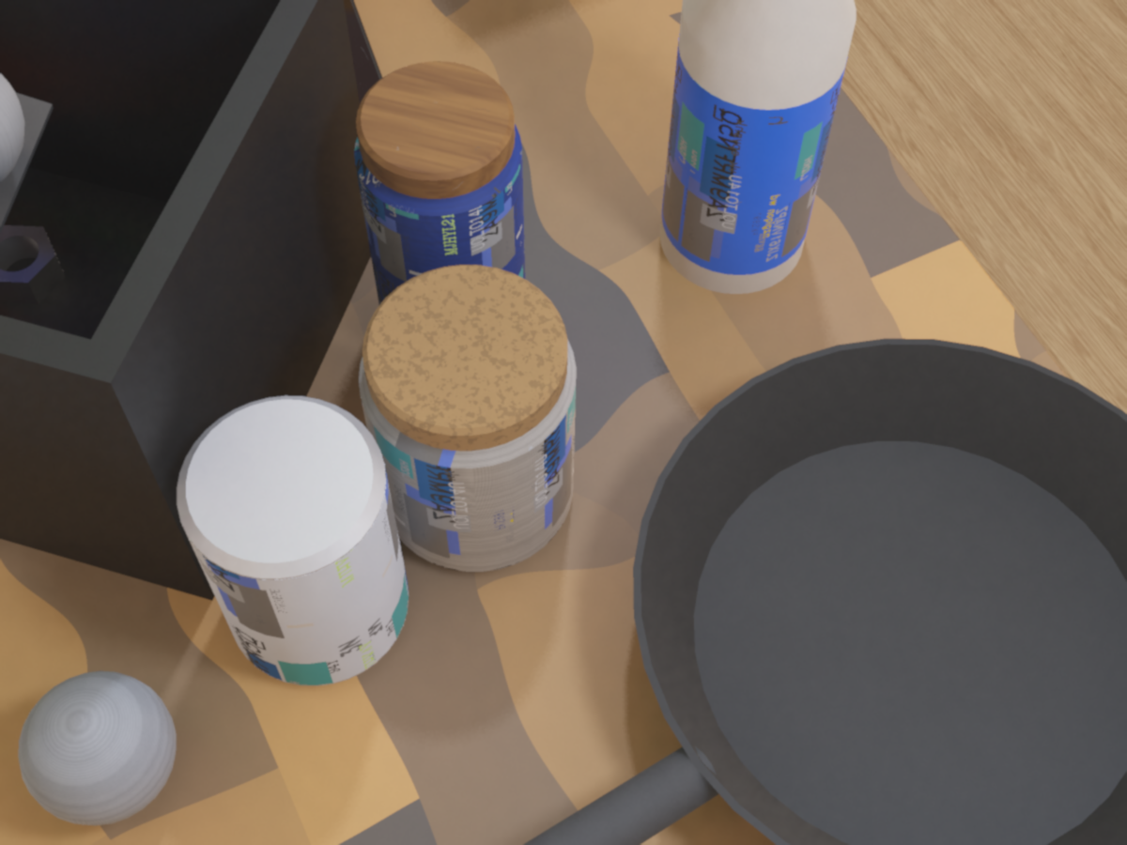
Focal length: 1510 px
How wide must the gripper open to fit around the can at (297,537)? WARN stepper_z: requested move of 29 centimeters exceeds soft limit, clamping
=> 7.2 centimeters
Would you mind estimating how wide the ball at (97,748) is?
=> 5.5 centimeters
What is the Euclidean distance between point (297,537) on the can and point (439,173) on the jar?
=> 15.1 centimeters
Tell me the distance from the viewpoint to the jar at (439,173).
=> 57.5 centimeters
